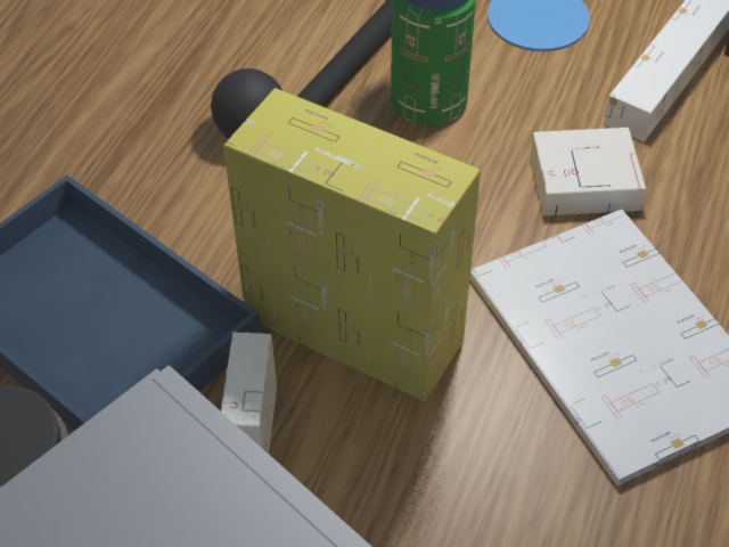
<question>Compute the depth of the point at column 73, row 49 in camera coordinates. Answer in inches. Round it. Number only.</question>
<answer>47</answer>
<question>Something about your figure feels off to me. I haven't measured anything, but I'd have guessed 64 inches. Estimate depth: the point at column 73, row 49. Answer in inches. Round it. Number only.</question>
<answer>47</answer>
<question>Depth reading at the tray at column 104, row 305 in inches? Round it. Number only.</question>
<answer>39</answer>
